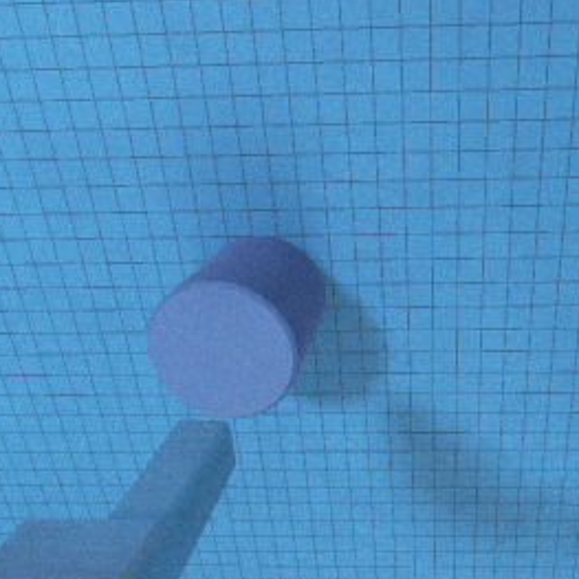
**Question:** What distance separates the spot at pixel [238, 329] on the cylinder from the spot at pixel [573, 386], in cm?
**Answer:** roughly 12.3 cm

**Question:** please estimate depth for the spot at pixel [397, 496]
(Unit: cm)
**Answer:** The spot at pixel [397, 496] sits about 23.7 cm away.

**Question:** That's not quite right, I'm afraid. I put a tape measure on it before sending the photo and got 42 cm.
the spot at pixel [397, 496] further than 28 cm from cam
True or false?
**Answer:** True

